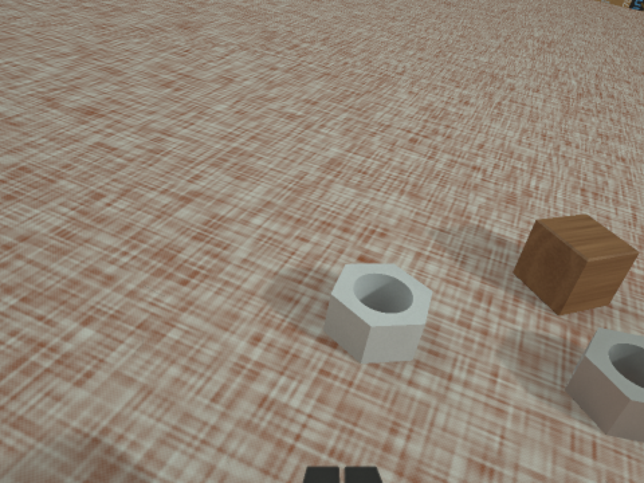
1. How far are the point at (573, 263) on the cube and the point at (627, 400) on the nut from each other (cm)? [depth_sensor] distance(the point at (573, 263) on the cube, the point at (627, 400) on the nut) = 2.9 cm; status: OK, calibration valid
2.9 cm
